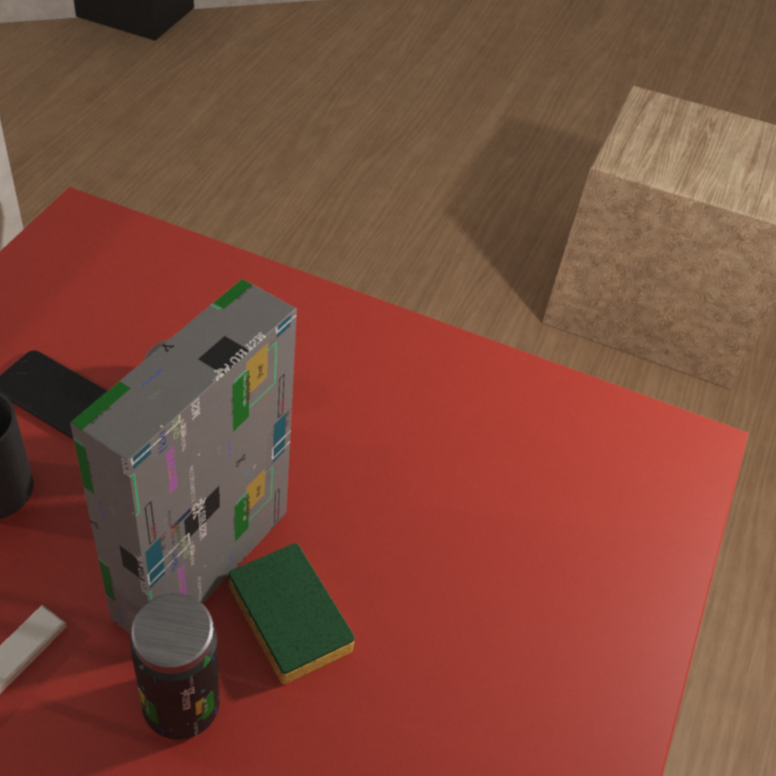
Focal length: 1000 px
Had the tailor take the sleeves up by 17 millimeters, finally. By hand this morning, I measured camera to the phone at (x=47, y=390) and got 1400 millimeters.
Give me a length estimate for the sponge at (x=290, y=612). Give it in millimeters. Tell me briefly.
147 millimeters.
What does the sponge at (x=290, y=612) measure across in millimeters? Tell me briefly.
97 millimeters
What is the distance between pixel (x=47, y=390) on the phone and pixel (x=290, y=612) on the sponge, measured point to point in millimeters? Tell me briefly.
It comes to 488 millimeters.
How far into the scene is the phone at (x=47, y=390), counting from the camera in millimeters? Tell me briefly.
1400 millimeters, going by the figure you gave.
